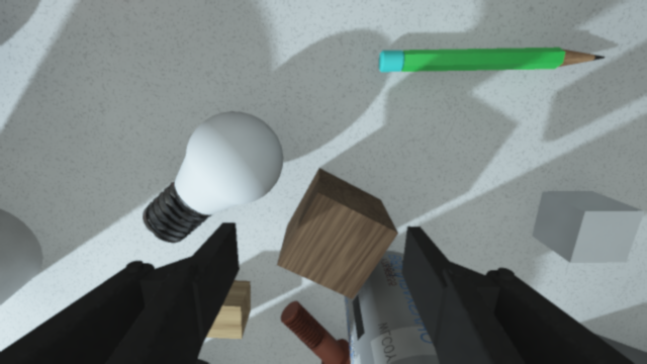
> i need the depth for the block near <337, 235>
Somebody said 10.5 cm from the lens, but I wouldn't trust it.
Around 13.5 cm
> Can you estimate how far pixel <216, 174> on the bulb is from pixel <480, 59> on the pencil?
Around 13.6 cm
